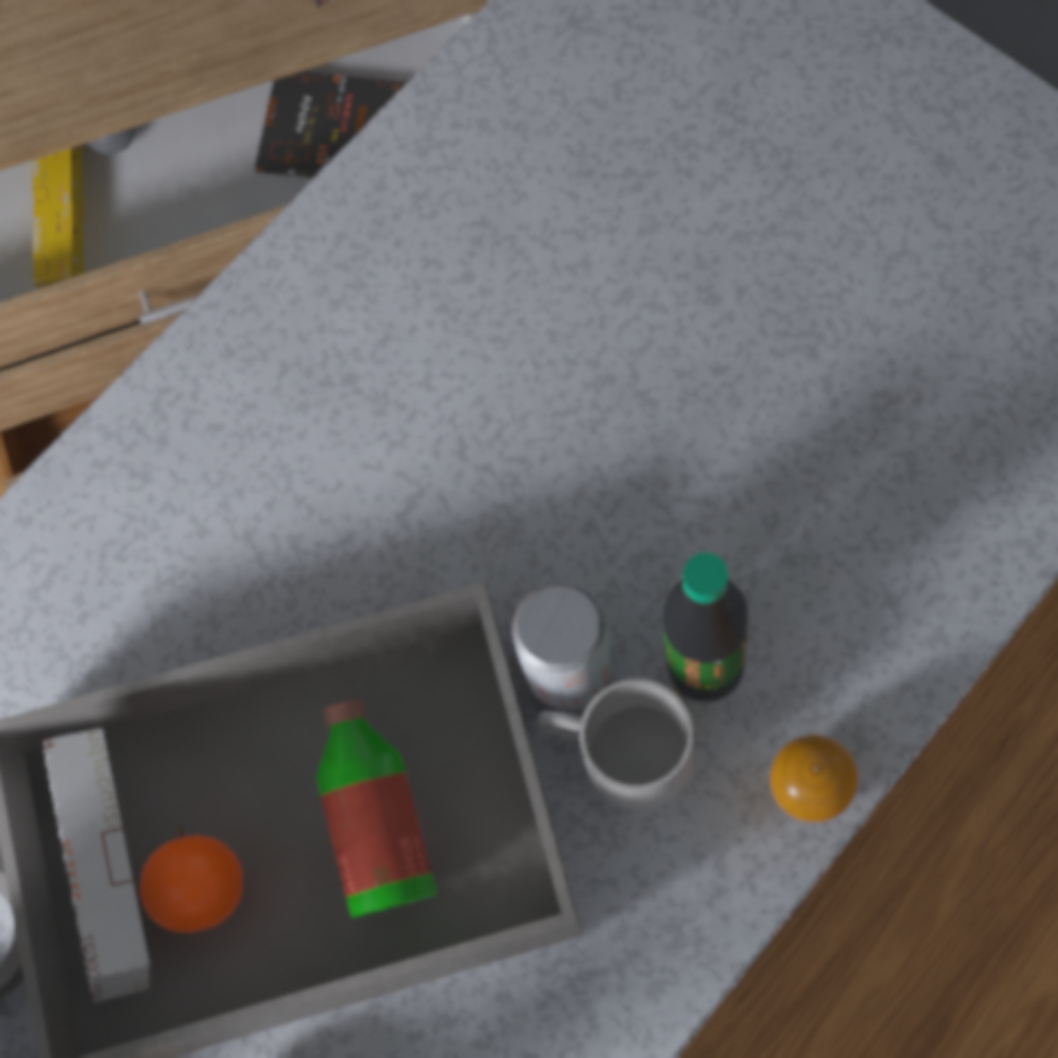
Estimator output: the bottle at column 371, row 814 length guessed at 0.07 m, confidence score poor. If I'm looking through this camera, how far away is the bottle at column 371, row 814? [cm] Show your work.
Physical span ≈ 14.9 cm
Edge pixels: (342, 704), (394, 905)
Span in the image = √((394 − 342)² + (905 − 704)²) = 208 px
Focal length ≈ 1960 px
Distance = focal length × physical span ÷ span in the image = 1960 × 14.9 ÷ 208 = 140.4 cm
